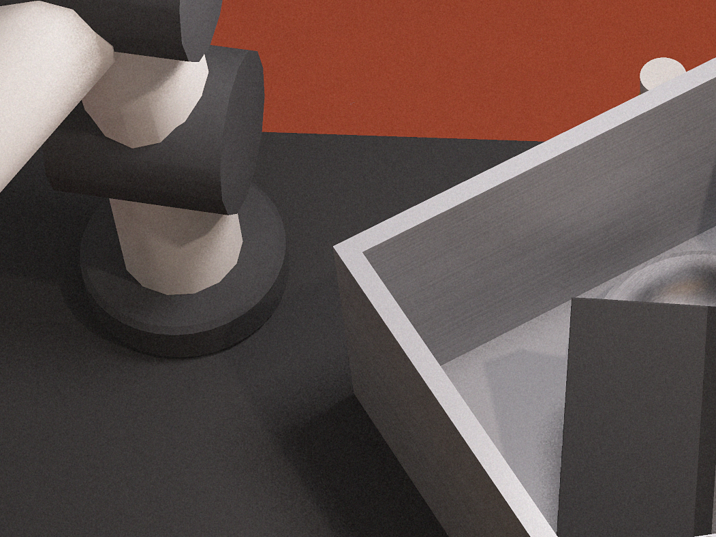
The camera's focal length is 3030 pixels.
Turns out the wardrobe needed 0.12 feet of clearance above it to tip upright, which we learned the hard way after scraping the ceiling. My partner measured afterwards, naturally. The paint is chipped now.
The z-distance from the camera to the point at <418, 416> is 6 feet.
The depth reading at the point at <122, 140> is 6 feet.
